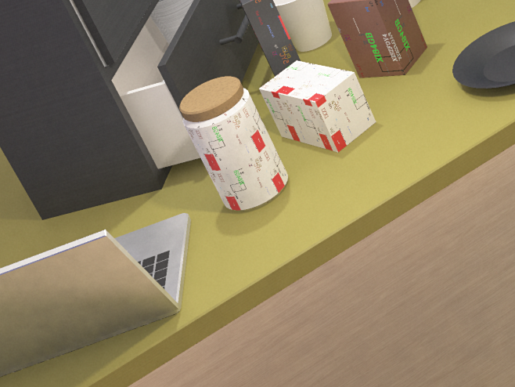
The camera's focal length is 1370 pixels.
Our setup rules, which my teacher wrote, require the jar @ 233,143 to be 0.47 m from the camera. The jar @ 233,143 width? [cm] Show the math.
Distance from the camera ≈ 166.7 cm
Opposite edges: (201, 160), (264, 128)
Apparent size = √((264 − 201)² + (160 − 128)²) = 71 px
Physical size = distance from the camera × apparent size / focal length = 166.7 × 71 / 1370 = 8.6 cm
